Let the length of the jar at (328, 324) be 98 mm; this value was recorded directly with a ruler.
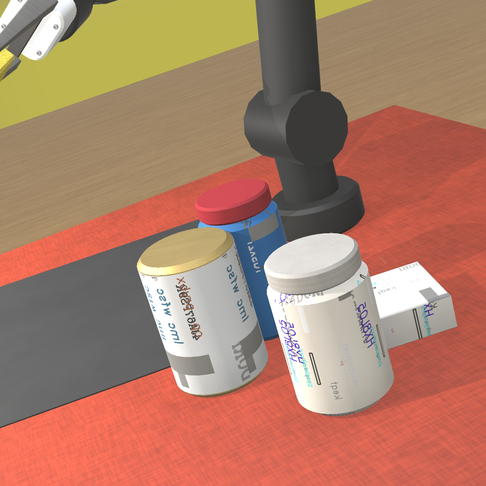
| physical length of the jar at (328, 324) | 98 mm |
